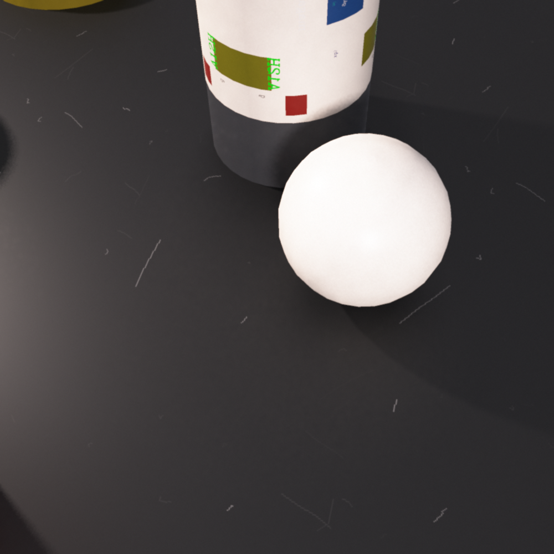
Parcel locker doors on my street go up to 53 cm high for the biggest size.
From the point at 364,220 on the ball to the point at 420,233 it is 2 cm.
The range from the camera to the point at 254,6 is 26 cm.
